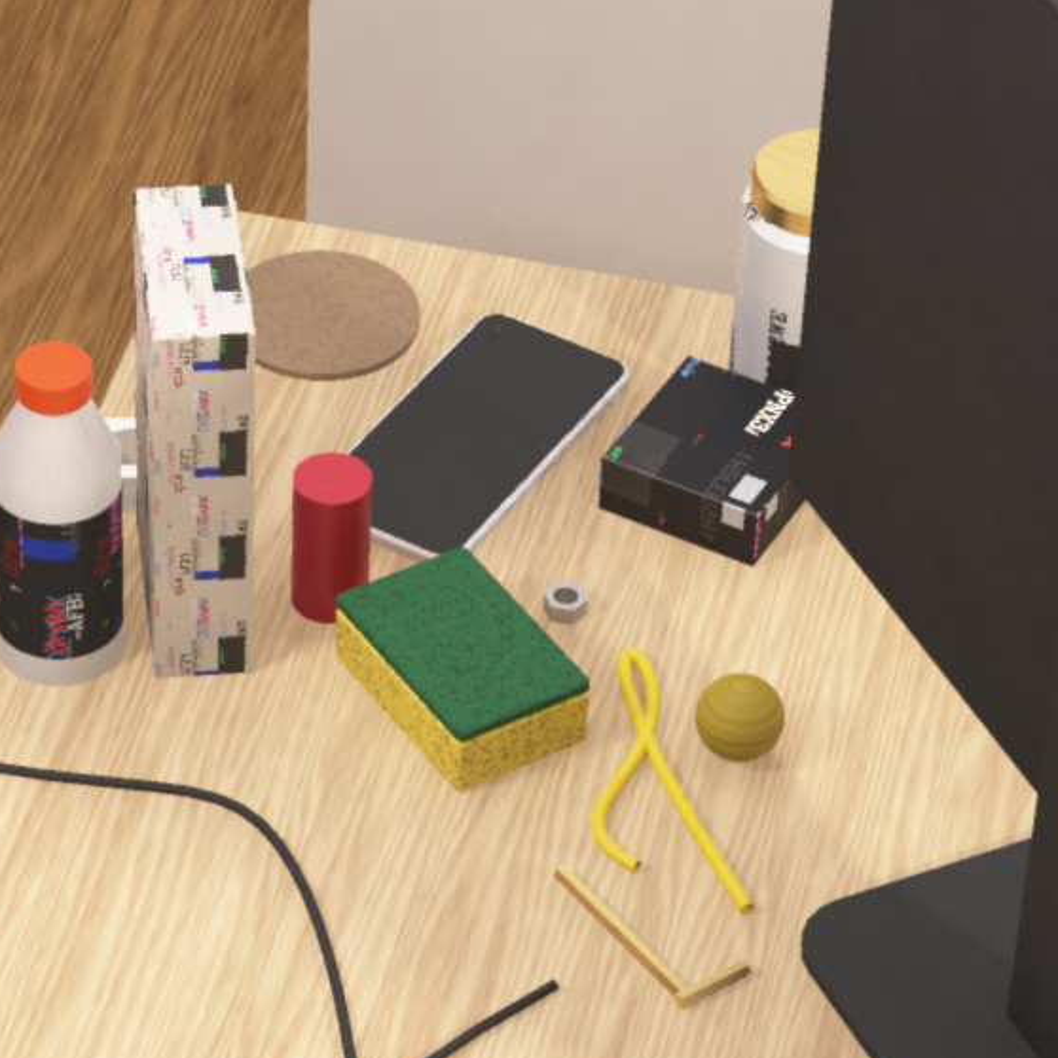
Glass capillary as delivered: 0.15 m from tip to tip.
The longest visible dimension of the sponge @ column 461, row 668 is 0.1 m.
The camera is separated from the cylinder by 2.24 m.
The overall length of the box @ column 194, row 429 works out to 0.2 m.
